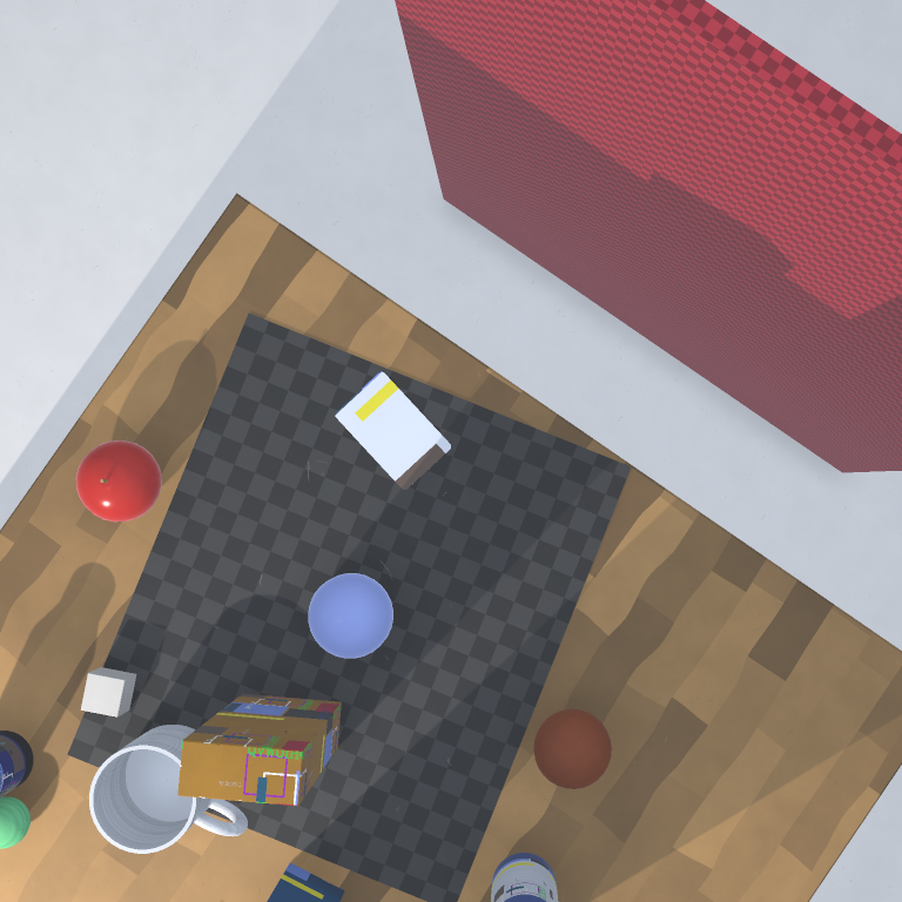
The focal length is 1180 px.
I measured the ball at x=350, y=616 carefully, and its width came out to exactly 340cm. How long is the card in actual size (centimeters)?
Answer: About 8.5cm
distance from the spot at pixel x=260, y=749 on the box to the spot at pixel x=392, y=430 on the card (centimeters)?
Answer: About 29.1cm
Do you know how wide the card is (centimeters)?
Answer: About 5.3cm
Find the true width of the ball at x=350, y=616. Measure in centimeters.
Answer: 340cm can't be right. It looks like about 6.4cm.
